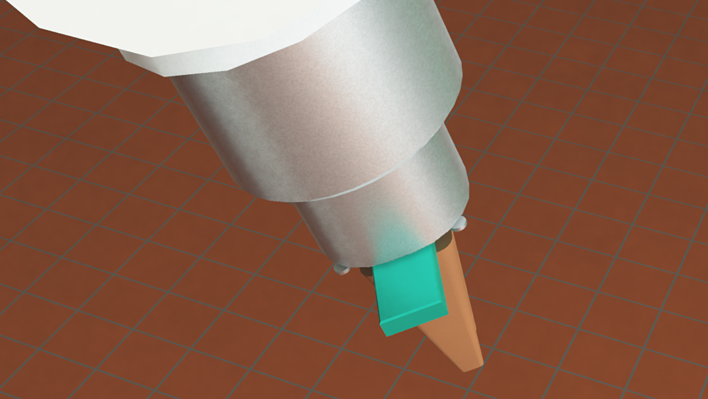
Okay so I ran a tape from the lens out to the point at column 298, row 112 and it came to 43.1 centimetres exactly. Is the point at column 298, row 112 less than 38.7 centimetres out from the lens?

no

